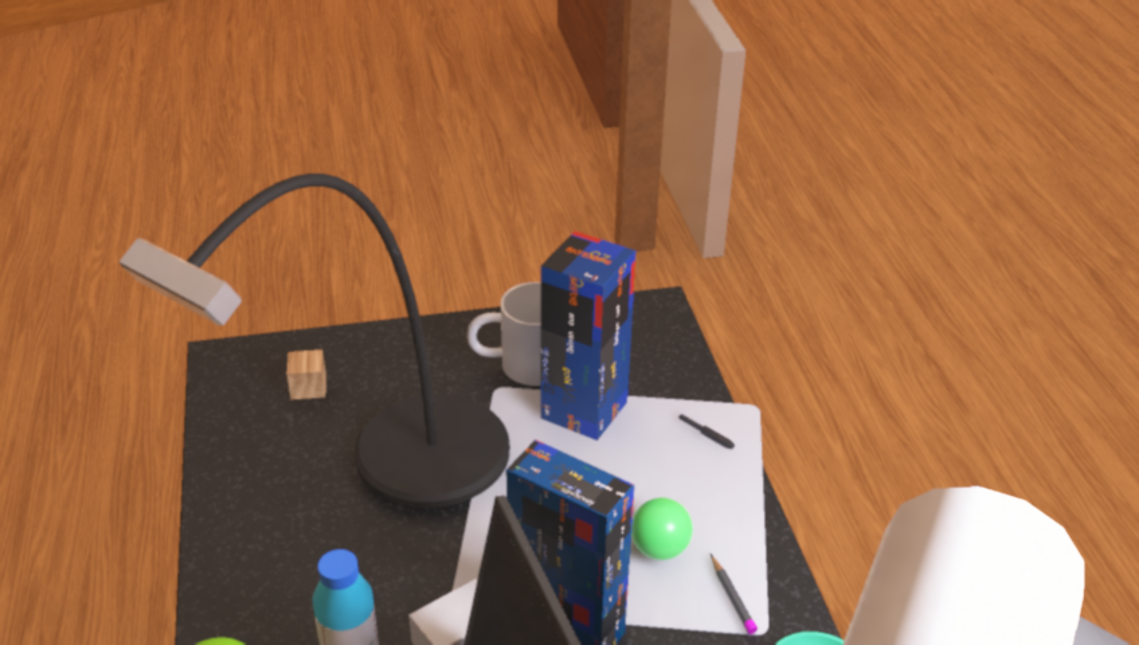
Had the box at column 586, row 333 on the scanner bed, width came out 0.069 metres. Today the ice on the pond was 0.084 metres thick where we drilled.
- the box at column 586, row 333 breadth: 0.069 metres
